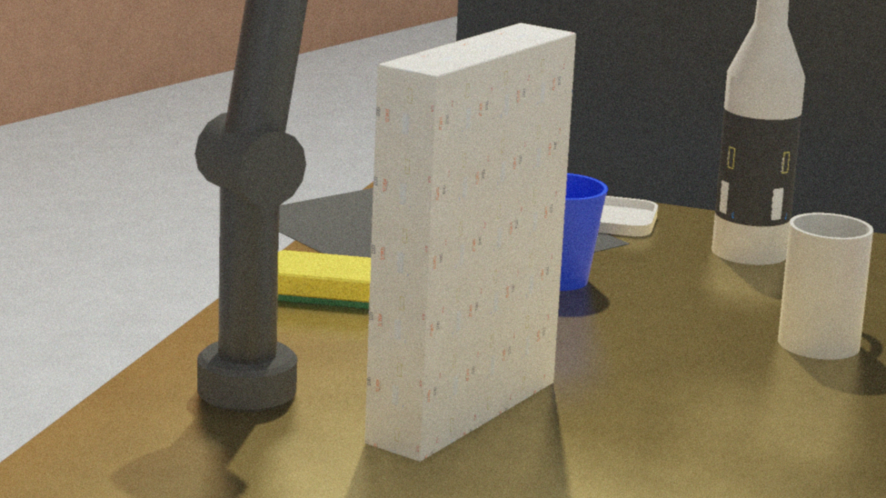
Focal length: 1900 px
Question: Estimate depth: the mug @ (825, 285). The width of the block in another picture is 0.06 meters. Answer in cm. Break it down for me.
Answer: Real size ≈ 6.9 cm
Edges: (785, 281), (865, 290)
Size in pixels = sqrt((865 - 785)^2 + (290 - 281)^2) = 81 px
Depth = focal length * real size / size in pixels = 1900 * 6.9 / 81 = 161.9 cm
